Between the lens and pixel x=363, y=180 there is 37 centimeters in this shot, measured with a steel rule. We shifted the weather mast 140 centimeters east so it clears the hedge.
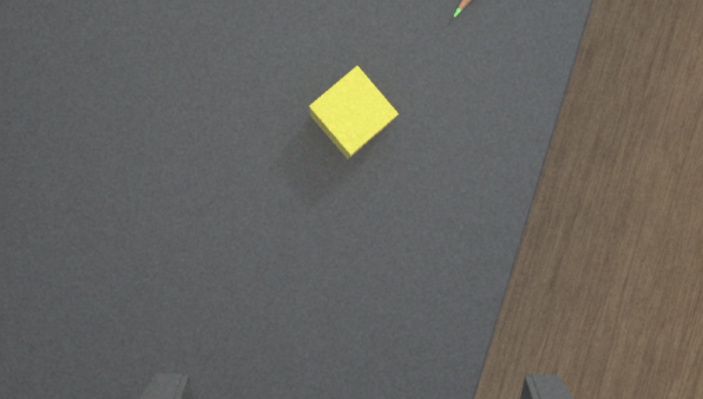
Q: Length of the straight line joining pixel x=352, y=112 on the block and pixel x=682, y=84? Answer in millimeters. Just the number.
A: 774
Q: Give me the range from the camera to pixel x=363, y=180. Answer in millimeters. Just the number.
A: 370
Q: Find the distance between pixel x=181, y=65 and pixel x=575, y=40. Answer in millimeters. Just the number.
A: 263
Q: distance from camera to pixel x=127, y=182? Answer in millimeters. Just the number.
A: 362
